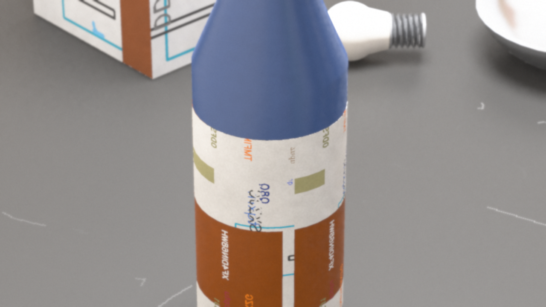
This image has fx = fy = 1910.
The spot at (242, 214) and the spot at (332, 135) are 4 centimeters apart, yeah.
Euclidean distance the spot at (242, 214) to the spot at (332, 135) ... 4 centimeters.
